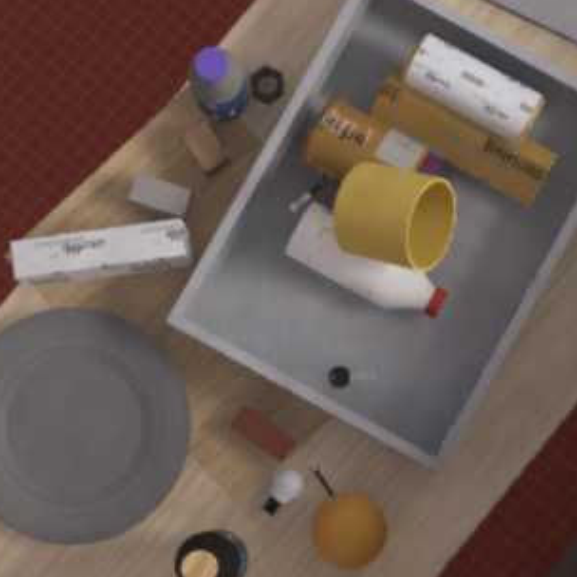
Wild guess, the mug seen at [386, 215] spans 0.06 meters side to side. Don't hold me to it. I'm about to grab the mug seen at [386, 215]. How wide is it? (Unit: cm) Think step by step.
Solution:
Distance ≈ 179.6 cm
Endpoints: (383, 260), (405, 171)
Size in pixels = √((405 − 383)² + (260 − 171)²) = 92 px
Focal length ≈ 1940 px
Physical size = distance × size in pixels ÷ focal length = 179.6 × 92 ÷ 1940 = 8.5 cm
